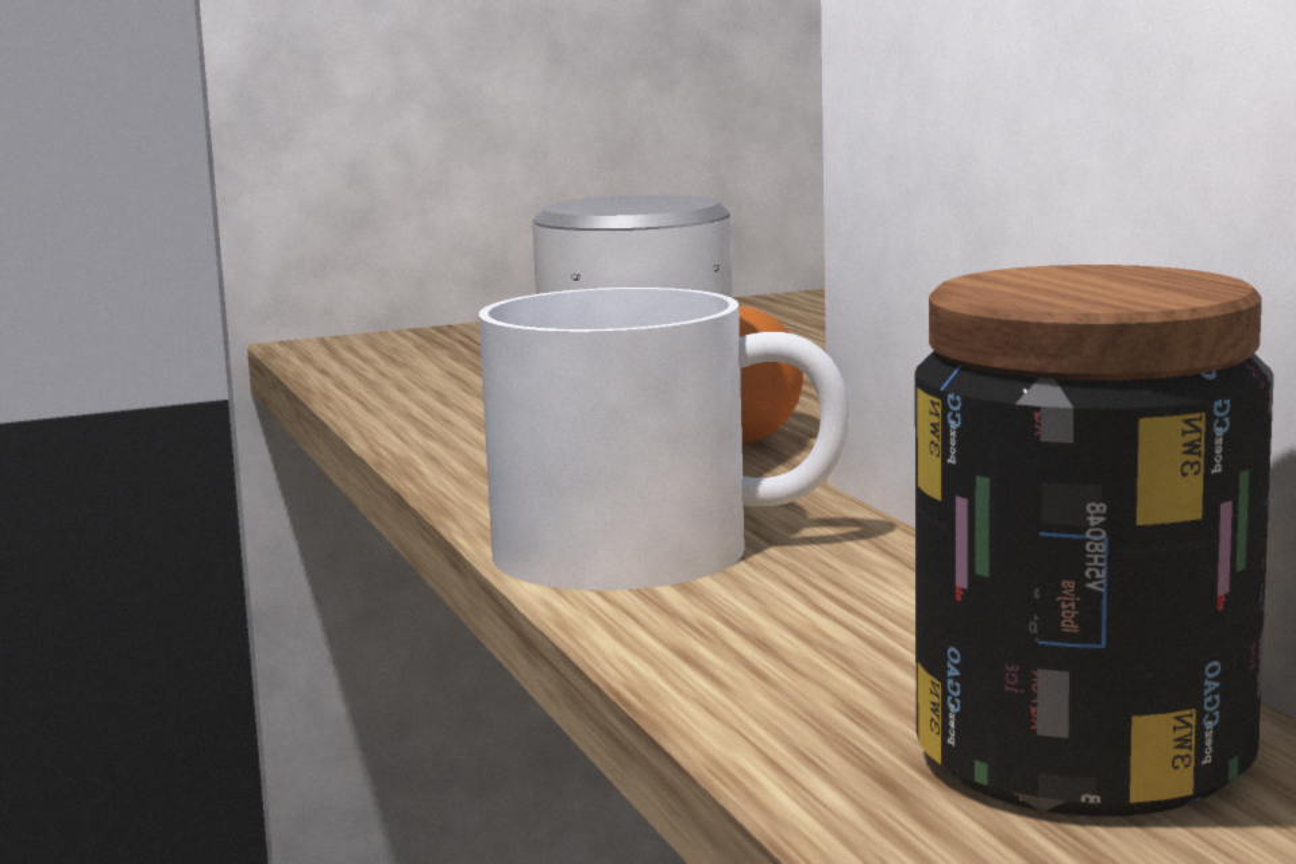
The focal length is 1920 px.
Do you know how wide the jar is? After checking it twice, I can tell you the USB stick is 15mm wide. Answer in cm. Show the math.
Distance from the camera ≈ 44.9 cm
Endpoints: (915, 540), (1266, 540)
Size in pixels = 1266 - 915 = 351 px
Real size = distance from the camera * size in pixels / focal length = 44.9 * 351 / 1920 = 8.2 cm
